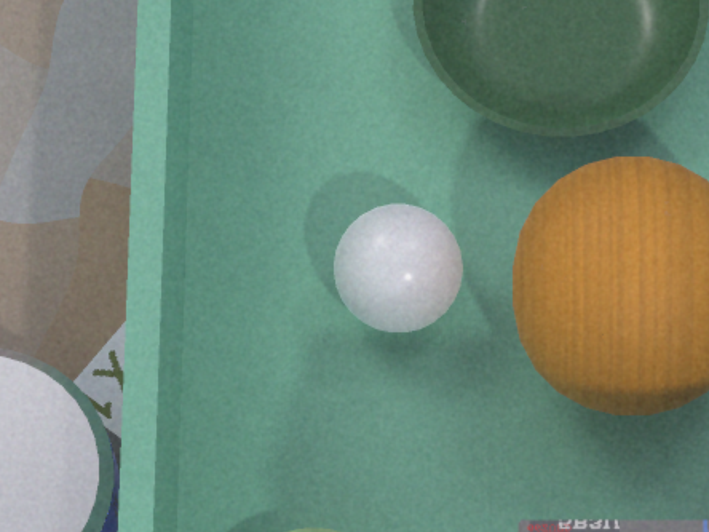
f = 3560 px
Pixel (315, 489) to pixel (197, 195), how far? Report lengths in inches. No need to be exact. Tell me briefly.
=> From pixel (315, 489) to pixel (197, 195) it is 4in.
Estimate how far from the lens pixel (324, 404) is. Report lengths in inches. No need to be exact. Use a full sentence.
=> Relative to the camera, pixel (324, 404) sits at a depth of 44in.
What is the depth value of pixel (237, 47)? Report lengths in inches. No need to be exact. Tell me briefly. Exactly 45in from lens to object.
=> The depth at pixel (237, 47) is 45in.
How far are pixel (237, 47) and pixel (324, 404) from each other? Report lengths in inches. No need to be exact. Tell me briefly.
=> Going straight from pixel (237, 47) to pixel (324, 404) covers 5in.
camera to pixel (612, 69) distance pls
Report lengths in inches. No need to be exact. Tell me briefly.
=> Pixel (612, 69) is at a depth of 45in.
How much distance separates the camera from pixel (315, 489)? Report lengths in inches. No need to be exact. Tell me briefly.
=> Measured from the camera, pixel (315, 489) is 43in away.
